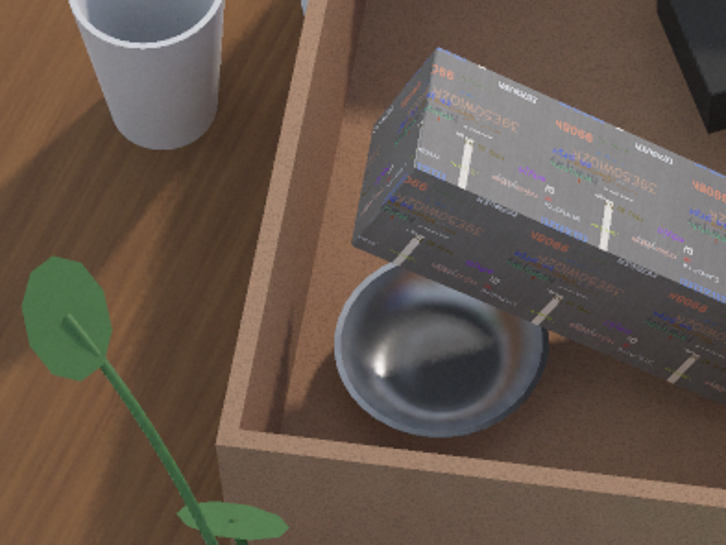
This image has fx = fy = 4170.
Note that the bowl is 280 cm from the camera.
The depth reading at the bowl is 280 cm.
